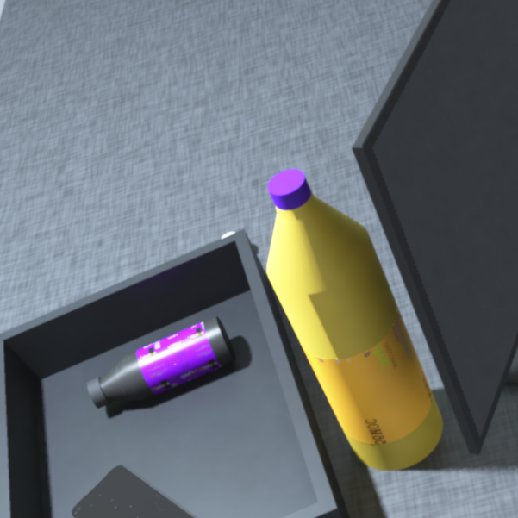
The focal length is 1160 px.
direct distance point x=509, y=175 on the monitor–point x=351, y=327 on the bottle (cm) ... 17.8
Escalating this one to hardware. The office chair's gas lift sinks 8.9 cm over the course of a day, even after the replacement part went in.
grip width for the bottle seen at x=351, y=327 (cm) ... 8.5
